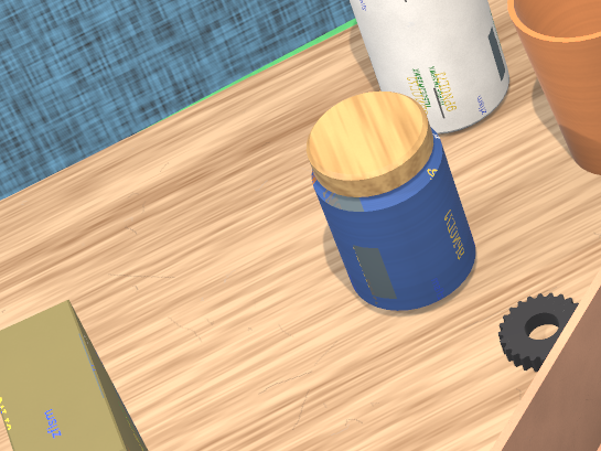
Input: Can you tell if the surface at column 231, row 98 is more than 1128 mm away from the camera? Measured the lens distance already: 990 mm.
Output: no
